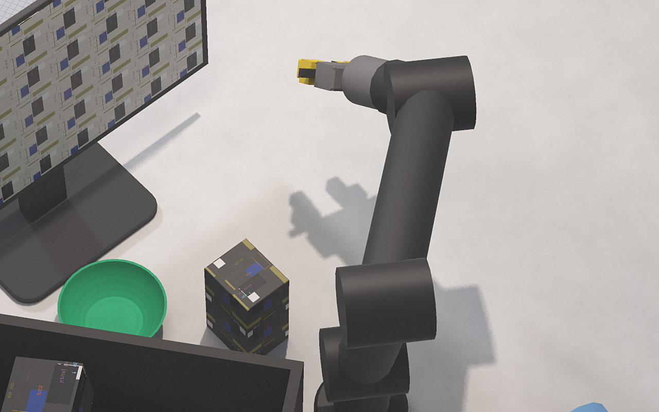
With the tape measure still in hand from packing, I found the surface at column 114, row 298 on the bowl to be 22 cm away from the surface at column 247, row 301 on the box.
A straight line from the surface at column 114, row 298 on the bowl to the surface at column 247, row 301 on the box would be 22 cm long.
